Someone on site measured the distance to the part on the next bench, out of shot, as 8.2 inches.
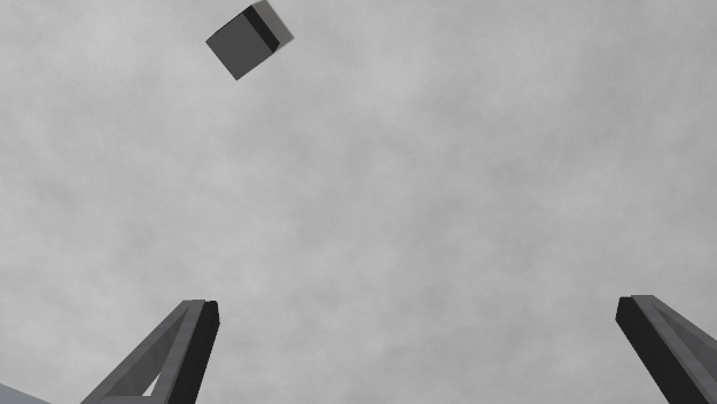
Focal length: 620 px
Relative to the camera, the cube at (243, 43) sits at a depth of 11.5 inches.
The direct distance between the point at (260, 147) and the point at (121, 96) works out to 3.1 inches.
